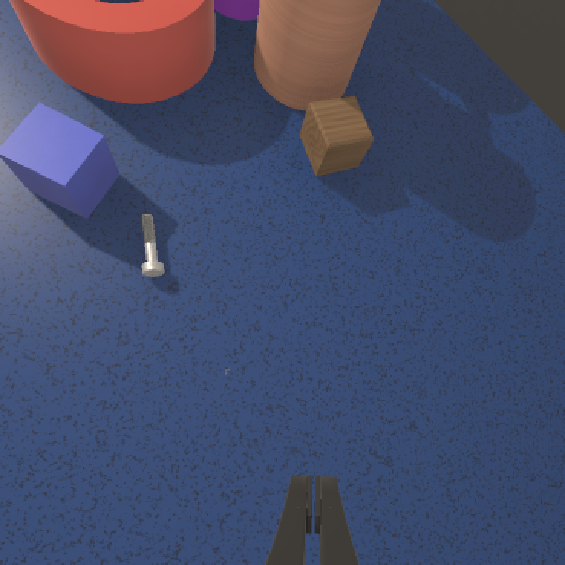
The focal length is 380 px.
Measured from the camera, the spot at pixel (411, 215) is 27 centimeters away.
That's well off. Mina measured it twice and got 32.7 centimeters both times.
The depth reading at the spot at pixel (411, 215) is 32.7 centimeters.
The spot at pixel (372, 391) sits 27.3 centimeters from the camera.
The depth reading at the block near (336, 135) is 29 centimeters.
